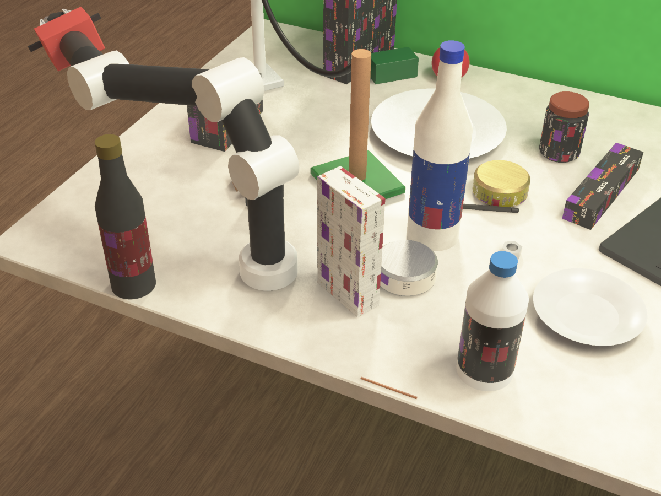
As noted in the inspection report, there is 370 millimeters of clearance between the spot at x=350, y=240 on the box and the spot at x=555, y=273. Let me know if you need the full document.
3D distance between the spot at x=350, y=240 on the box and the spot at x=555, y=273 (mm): 370
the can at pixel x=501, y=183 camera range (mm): 1621
